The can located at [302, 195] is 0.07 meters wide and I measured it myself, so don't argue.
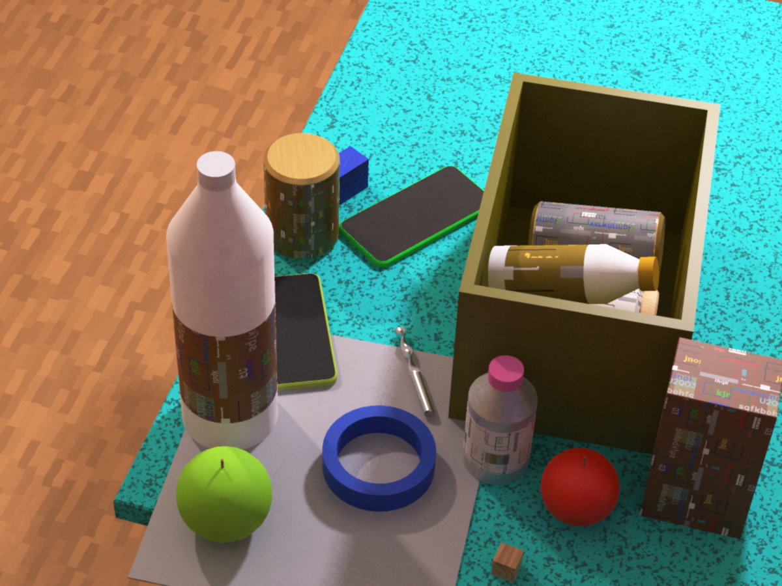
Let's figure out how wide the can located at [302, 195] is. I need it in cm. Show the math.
True size = 7.0 cm (from the question)
There's nothing to calculate: the width is 7.0 cm.
